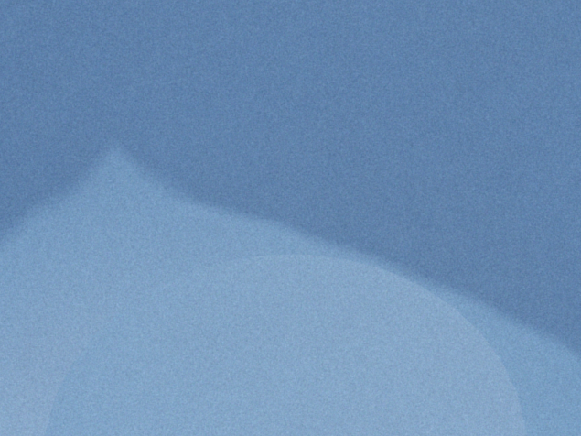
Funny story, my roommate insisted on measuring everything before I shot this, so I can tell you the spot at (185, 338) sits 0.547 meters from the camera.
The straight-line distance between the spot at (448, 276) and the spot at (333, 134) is 0.031 meters.
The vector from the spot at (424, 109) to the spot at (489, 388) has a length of 0.049 meters.
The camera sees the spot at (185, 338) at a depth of 0.547 meters.
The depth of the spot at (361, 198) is 0.56 meters.
